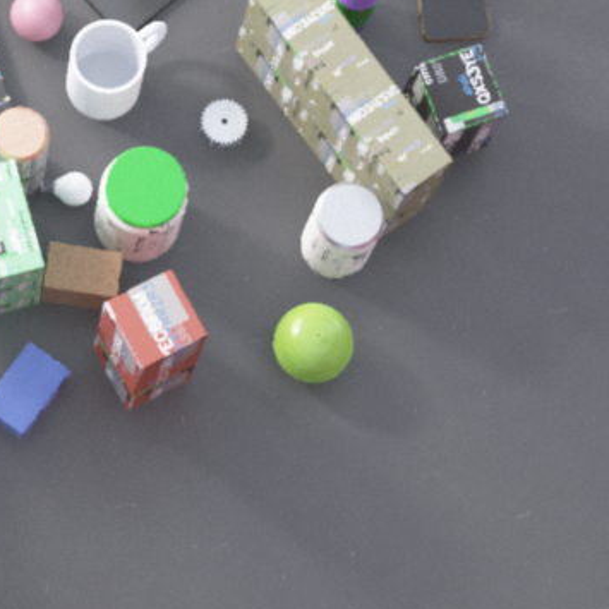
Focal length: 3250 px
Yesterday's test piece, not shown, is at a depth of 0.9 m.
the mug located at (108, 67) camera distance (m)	3.2
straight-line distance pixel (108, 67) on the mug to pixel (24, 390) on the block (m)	0.3
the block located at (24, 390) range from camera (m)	3.1
